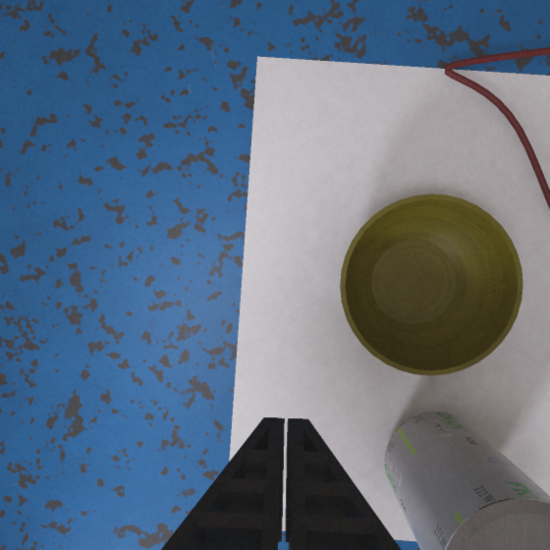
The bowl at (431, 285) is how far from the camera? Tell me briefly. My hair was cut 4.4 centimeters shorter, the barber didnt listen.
31.2 centimeters or so.
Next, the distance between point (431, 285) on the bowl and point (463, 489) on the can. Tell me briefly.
Roughly 13 centimeters.
